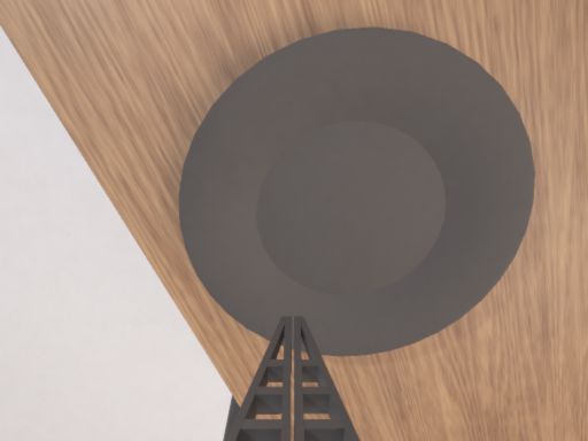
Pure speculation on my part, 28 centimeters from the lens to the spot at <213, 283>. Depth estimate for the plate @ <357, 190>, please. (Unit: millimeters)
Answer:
Roughly 222mm.
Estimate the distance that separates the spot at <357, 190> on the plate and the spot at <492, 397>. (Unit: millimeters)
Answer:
Roughly 252mm.
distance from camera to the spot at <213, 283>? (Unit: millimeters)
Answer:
Roughly 236mm.
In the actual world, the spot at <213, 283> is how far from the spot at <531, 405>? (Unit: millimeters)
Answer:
Roughly 323mm.
